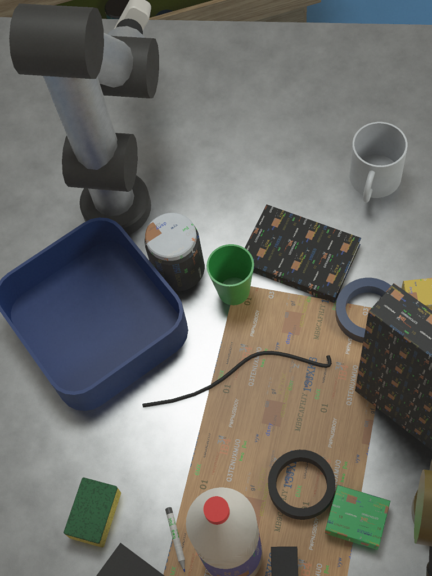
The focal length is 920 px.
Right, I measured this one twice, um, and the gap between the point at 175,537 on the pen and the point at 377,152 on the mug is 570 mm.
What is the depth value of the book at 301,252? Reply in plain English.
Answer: The depth is 1166 mm.
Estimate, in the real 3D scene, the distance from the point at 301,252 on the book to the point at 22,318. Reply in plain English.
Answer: It comes to 368 mm.
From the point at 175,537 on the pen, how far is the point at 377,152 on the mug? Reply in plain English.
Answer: From what you told me, 570 mm.
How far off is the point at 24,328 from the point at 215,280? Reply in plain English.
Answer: 261 mm
